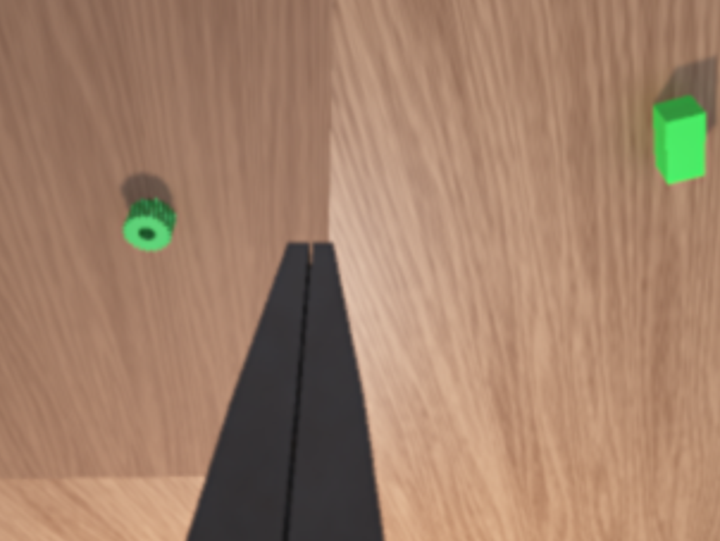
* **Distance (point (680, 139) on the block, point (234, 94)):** 10.7 inches.
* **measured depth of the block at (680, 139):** 15.3 inches.
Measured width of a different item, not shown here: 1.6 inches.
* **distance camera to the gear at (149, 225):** 16.8 inches.
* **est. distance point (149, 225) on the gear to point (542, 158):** 10.2 inches.
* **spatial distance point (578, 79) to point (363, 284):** 8.5 inches.
